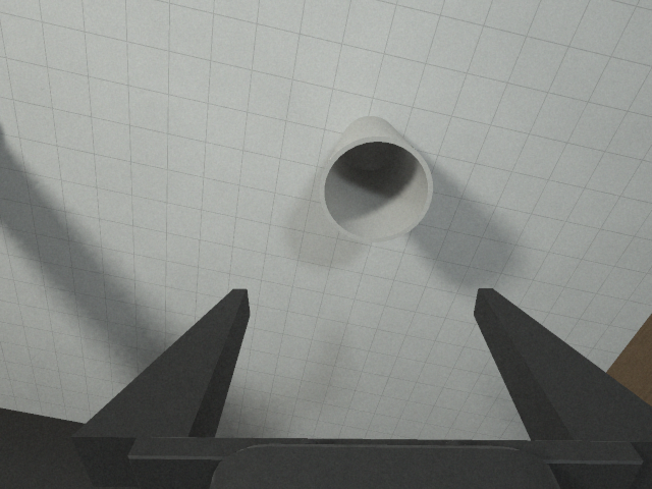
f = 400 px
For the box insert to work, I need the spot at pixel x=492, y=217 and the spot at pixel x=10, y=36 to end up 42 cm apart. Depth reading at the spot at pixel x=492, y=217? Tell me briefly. 36.4 cm or so.
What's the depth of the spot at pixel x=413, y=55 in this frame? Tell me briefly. 30.4 cm.
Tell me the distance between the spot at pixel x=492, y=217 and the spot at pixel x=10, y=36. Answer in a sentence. It comes to 42.4 cm.
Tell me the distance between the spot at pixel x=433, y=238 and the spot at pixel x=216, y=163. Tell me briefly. Roughly 21 cm in a straight line.
